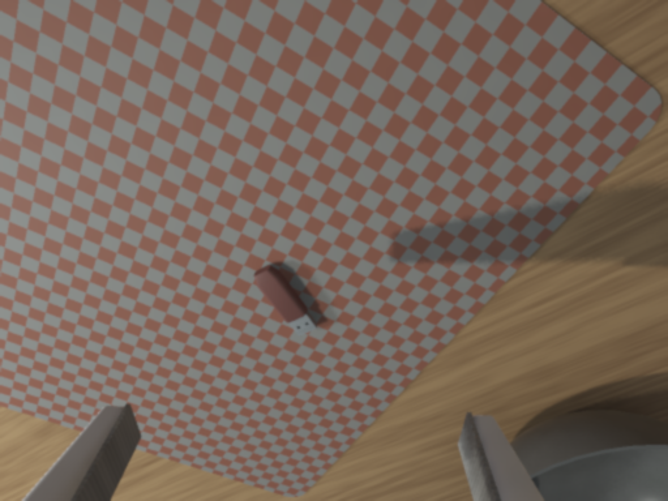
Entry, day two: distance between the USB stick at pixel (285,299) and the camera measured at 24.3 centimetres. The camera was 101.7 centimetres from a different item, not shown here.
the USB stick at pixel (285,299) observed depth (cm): 24.3
